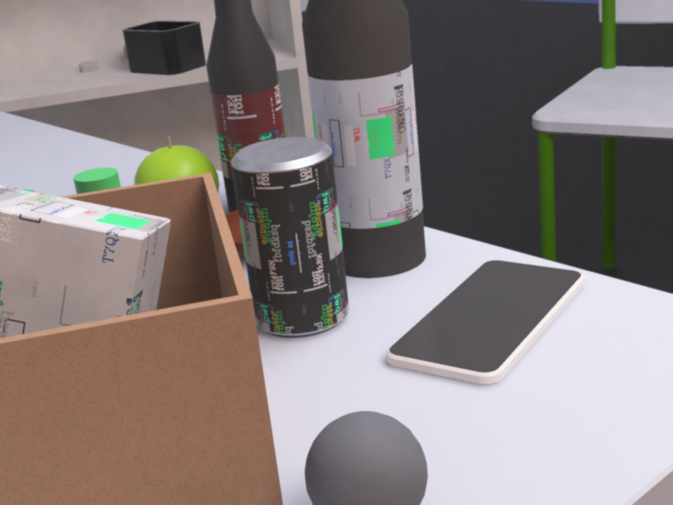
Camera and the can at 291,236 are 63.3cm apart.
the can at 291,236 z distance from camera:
63.3cm.
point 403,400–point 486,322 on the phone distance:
9.5cm.
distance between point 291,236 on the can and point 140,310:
16cm.
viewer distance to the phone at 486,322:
63.9cm.
